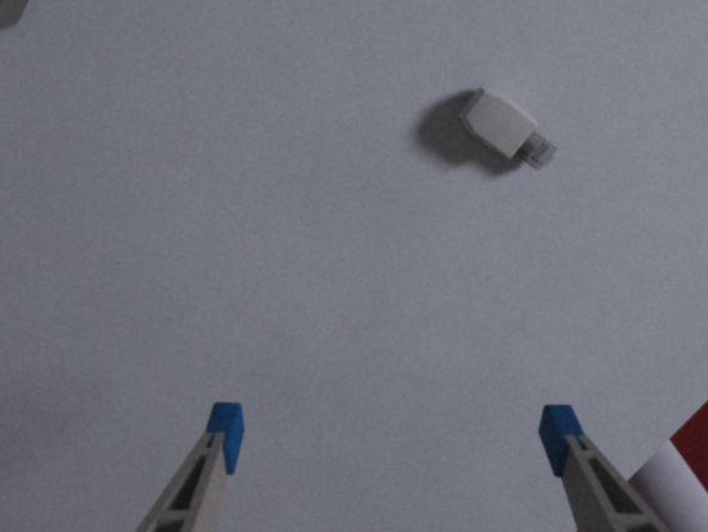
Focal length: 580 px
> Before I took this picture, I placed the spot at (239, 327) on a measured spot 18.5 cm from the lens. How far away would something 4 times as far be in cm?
74 cm
